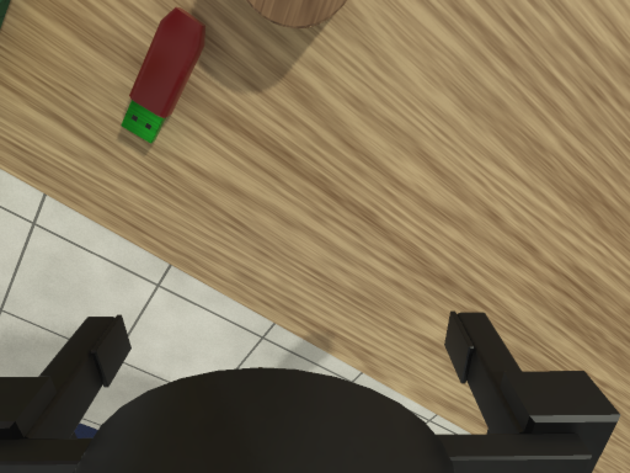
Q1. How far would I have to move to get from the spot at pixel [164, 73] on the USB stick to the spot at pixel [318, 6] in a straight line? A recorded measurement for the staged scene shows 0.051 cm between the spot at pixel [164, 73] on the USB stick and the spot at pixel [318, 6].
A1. That 0.051 cm doesn't fit this picture. I'd estimate 5.7 cm.

